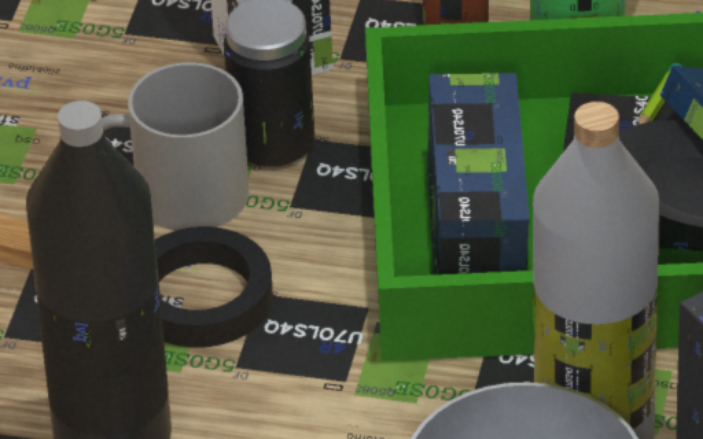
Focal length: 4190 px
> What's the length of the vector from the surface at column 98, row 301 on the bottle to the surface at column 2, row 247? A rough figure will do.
0.3 metres
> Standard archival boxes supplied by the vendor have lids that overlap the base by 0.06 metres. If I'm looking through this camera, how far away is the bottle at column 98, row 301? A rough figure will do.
3 metres
